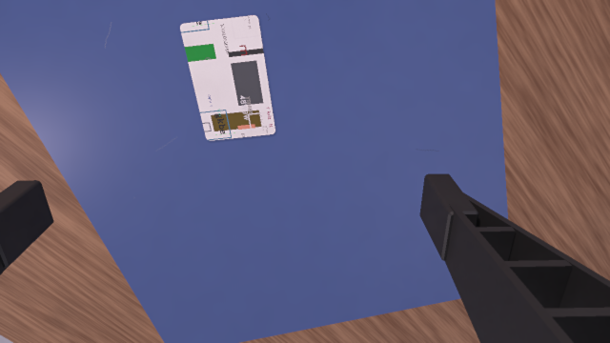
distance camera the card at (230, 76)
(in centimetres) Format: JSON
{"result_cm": 29}
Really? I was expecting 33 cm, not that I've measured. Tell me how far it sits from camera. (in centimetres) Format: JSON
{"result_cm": 29}
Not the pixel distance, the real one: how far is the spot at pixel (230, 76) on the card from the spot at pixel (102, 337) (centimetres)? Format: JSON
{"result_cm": 30.4}
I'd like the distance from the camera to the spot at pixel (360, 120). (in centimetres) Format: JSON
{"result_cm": 30.5}
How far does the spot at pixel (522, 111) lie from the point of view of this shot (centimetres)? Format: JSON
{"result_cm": 30.3}
